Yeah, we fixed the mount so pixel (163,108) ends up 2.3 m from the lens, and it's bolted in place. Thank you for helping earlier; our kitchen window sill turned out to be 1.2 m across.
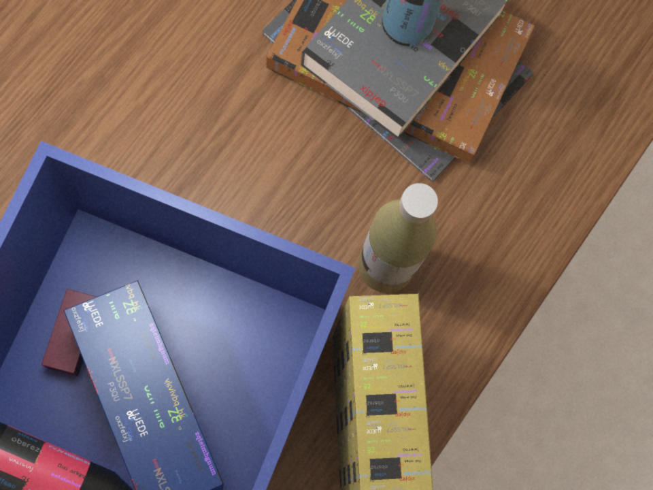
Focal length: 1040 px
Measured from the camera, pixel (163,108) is 2.3 m away.
